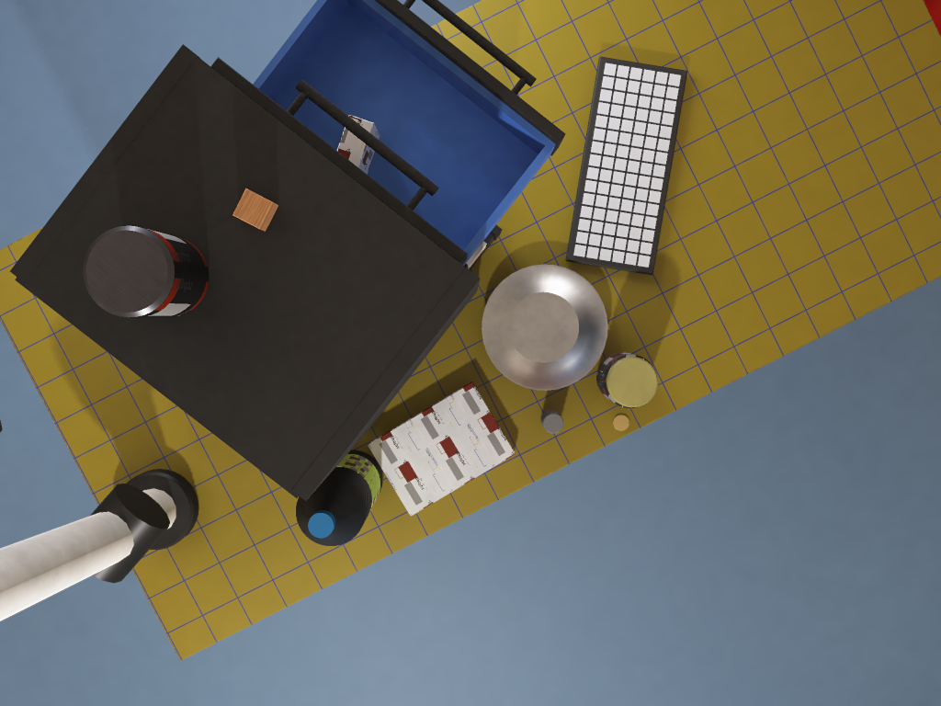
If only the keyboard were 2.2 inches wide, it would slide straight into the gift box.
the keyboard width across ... 5 inches.
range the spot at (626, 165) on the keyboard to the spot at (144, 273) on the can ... 32.4 inches.
